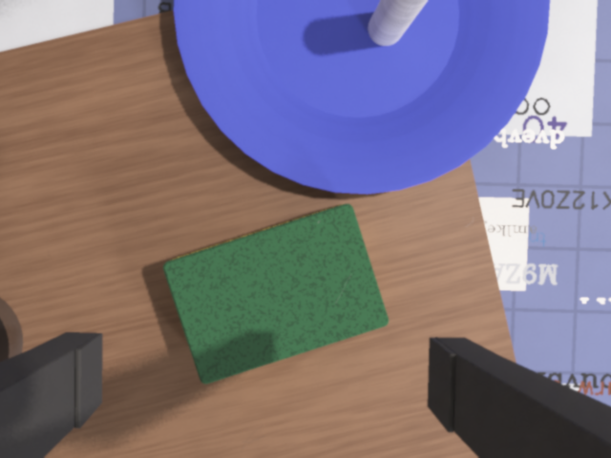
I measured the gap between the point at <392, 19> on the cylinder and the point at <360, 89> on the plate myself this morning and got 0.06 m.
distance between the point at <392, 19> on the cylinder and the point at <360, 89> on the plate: 0.06 m
